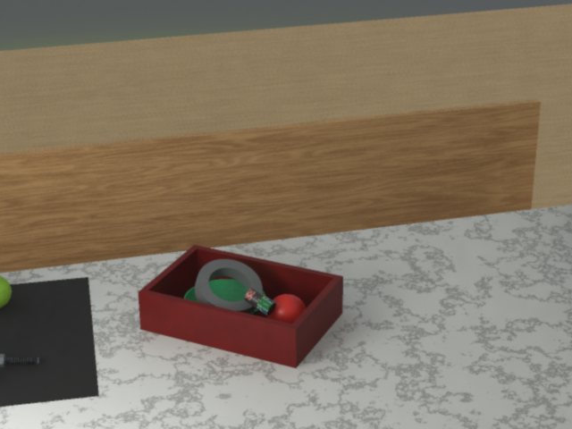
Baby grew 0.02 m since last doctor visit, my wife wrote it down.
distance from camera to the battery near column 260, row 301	1.99 m
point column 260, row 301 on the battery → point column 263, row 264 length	0.15 m
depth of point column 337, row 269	2.26 m
